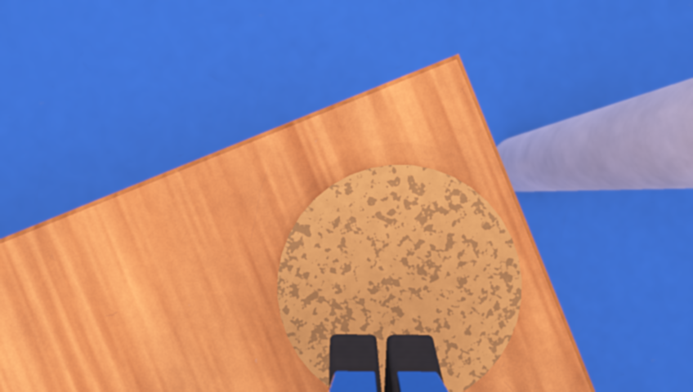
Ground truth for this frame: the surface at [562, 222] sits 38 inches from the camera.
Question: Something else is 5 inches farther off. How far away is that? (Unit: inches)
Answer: It works out to 43 inches.

